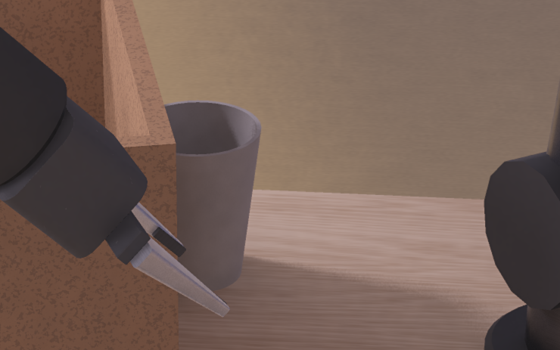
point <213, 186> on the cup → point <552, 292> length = 24.8 cm
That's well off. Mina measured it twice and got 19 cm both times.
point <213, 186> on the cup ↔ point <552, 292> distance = 19 cm
